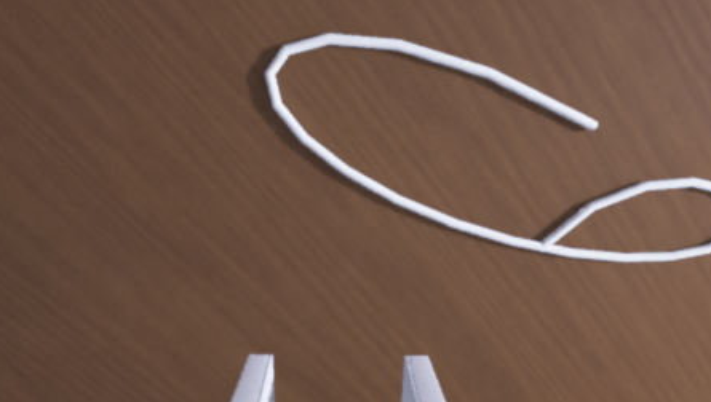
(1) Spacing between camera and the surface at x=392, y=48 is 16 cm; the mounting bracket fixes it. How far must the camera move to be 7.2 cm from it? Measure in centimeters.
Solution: 8.8
